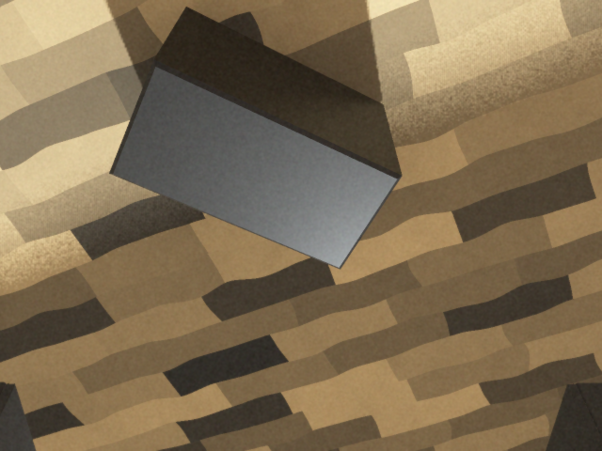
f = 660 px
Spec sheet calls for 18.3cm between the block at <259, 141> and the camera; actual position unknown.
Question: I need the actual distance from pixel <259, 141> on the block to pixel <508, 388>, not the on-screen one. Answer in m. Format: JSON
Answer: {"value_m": 0.243}

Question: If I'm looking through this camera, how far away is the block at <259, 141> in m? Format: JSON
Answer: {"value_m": 0.223}

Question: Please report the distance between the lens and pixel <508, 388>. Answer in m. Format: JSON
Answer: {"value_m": 0.382}

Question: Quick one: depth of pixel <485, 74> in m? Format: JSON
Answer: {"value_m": 0.282}

